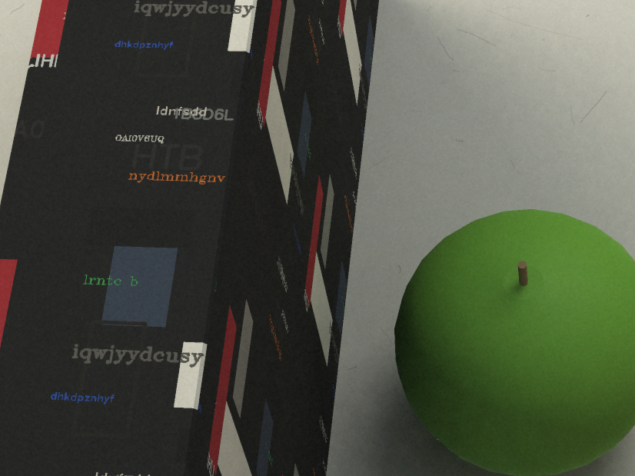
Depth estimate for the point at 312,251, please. 65.6 centimetres
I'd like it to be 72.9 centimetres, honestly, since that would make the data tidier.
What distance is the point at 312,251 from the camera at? 65.6 centimetres
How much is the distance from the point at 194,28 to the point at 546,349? 15.1 centimetres
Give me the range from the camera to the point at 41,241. 52.6 centimetres
